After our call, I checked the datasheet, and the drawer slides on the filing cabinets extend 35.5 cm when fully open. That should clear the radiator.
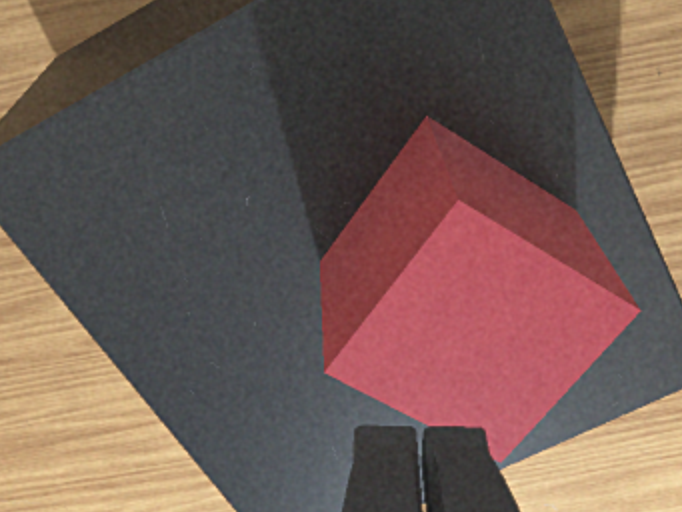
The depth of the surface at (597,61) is 26.2 cm.
